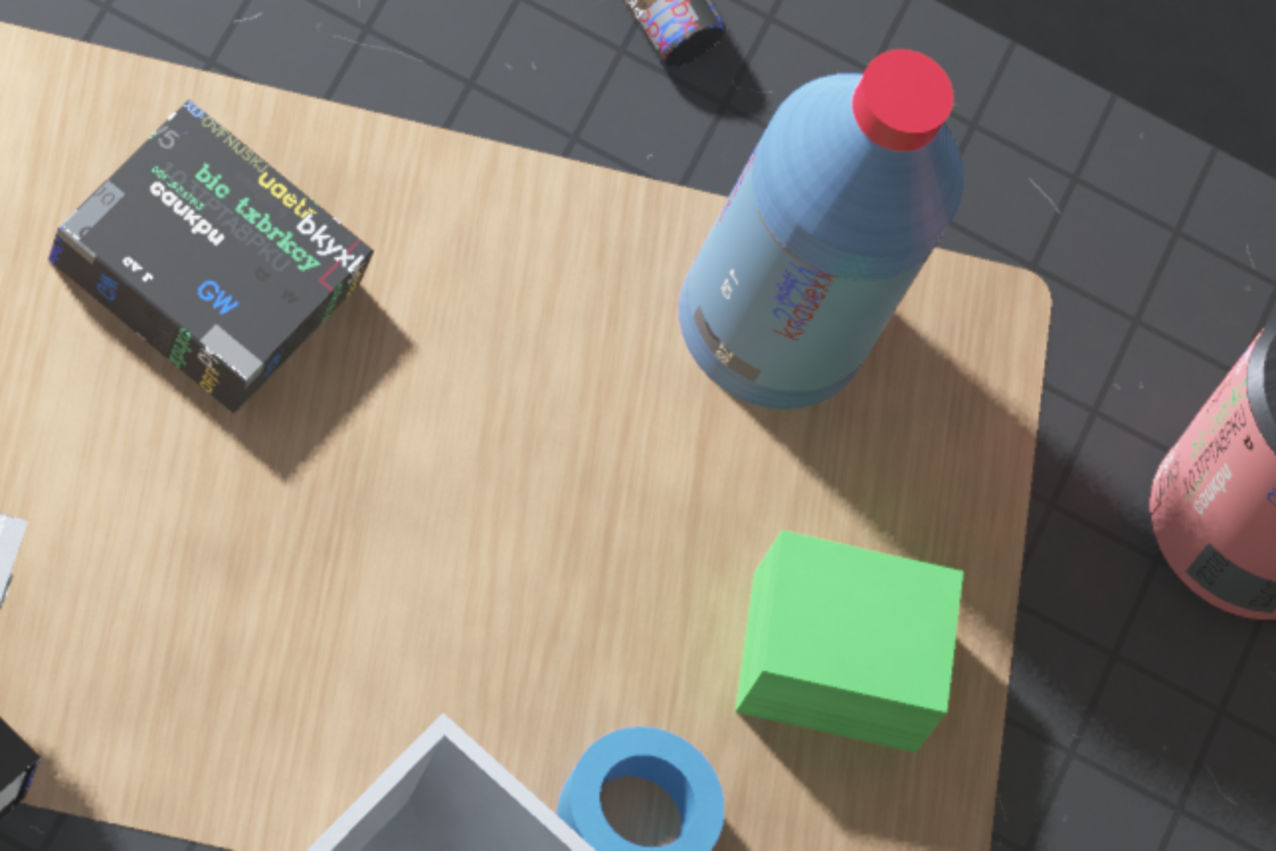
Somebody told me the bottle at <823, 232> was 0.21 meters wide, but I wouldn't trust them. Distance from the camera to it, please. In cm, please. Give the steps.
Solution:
True size ≈ 6.6 cm
Endpoints: (742, 173), (915, 277)
Apparent size = √((915 − 742)² + (277 − 173)²) = 202 px
Focal length ≈ 5510 px
Depth = focal length × true size / apparent size = 5510 × 6.6 / 202 = 180.0 cm
